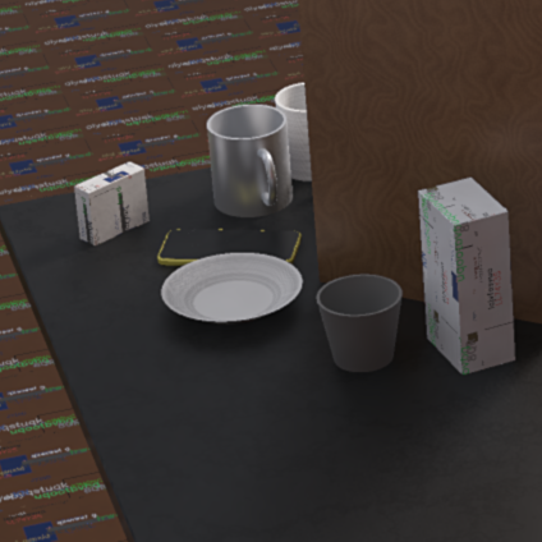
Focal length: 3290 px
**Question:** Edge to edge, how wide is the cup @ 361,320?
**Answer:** 0.08 metres

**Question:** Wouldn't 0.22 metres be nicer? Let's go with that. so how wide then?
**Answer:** 0.08 metres

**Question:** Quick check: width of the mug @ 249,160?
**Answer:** 0.09 metres

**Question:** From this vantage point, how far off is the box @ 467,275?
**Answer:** 3.43 metres

